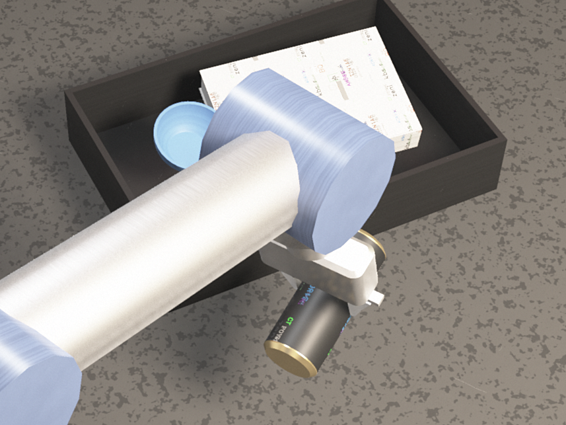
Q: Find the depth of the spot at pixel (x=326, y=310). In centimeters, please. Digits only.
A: 130.2
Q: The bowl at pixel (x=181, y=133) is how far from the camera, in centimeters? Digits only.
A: 155.9
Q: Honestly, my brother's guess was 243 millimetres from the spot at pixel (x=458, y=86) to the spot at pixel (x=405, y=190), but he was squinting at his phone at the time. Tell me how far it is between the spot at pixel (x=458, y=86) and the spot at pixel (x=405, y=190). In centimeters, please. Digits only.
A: 14.4
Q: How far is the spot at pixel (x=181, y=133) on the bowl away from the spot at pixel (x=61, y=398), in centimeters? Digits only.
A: 69
